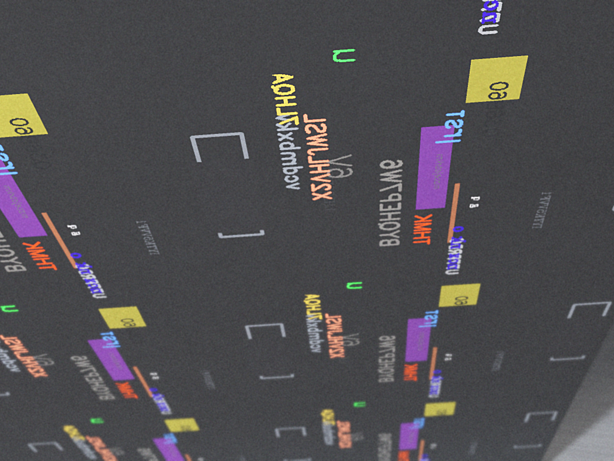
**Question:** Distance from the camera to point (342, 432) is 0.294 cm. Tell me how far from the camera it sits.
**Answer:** About 0.294 metres, going by the photo. Is 0.294 cm a typo?

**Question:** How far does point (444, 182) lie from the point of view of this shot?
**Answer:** 0.173 metres.

